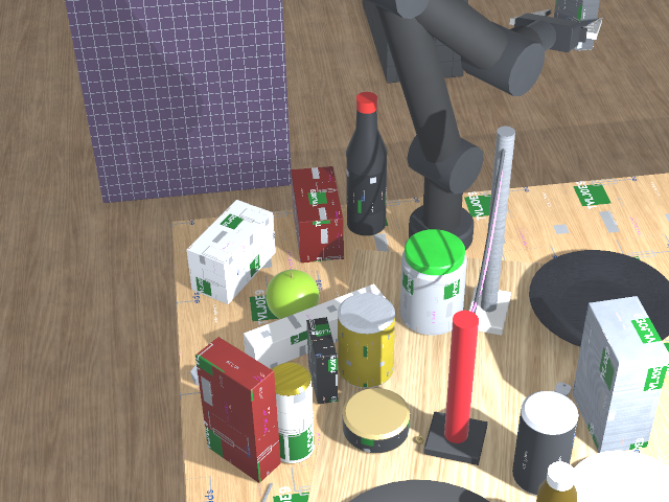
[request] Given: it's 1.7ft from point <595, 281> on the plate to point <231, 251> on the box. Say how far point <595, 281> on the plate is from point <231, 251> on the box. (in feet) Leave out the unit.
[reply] 1.7
